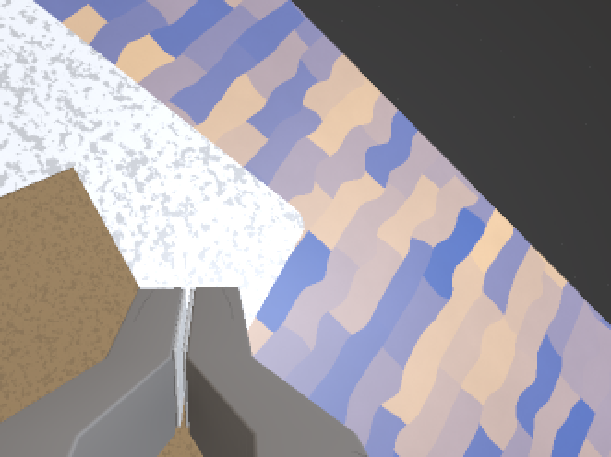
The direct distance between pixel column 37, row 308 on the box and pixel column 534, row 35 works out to 2346 mm.
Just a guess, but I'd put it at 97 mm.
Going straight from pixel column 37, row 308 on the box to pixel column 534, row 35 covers 2346 mm.
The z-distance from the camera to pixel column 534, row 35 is 2284 mm.
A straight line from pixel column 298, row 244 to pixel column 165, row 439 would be 313 mm long.
